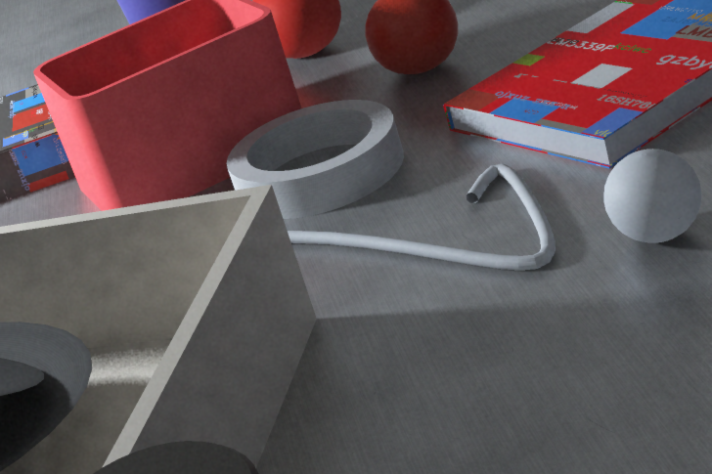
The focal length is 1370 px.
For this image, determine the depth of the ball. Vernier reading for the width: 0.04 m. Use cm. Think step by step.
True size = 4.0 cm (your figure)
Opposite edges: (609, 217), (696, 173)
Size in the image = sqrt((696 - 609)^2 + (217 - 173)^2) = 97 px
Distance = focal length * true size / size in the image = 1370 * 4.0 / 97 = 56.5 cm
